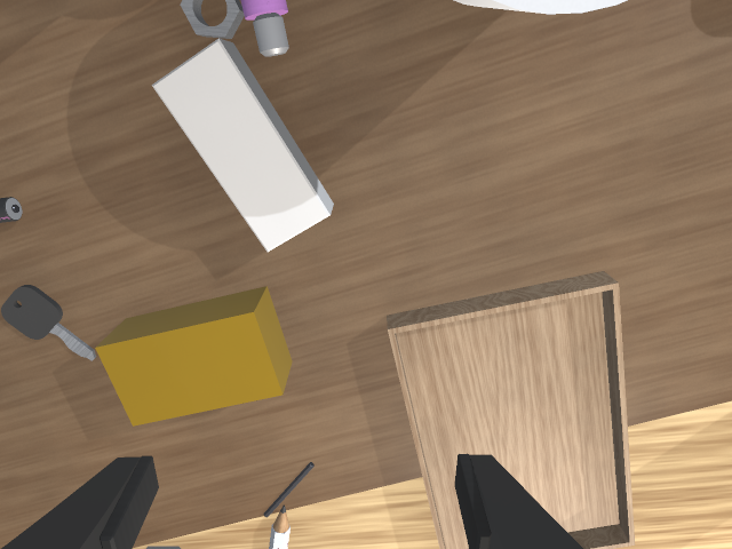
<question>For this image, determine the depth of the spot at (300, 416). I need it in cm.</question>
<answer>26.6 centimetres.</answer>
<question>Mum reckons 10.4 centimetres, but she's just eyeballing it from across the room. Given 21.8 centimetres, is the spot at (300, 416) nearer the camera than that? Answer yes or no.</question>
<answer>No.</answer>
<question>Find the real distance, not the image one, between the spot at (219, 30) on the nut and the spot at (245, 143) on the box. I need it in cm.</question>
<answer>4.3 centimetres.</answer>
